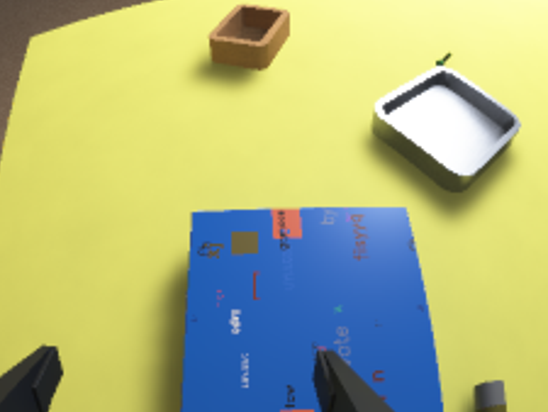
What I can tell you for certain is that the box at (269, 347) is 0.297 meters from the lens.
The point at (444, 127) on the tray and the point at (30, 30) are 3.645 meters apart.
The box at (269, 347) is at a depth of 0.297 meters.
